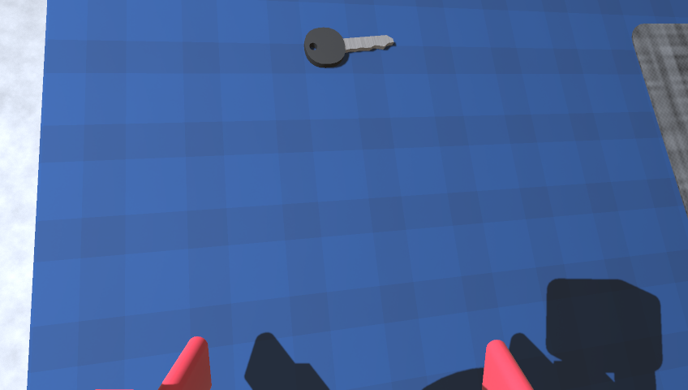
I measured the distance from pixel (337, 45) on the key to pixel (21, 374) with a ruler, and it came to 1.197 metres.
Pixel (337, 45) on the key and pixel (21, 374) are 1.197 metres apart.
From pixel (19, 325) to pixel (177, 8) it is 1.133 metres.
